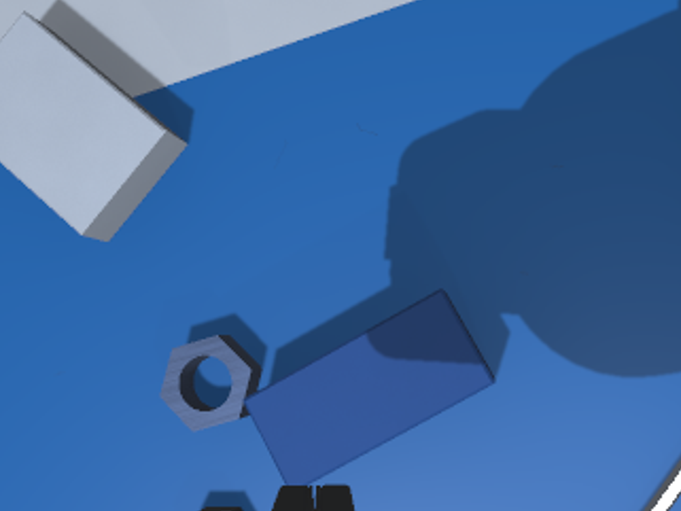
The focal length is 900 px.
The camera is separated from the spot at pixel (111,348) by 0.29m.
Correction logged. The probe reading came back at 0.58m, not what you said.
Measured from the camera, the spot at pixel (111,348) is 0.58m away.
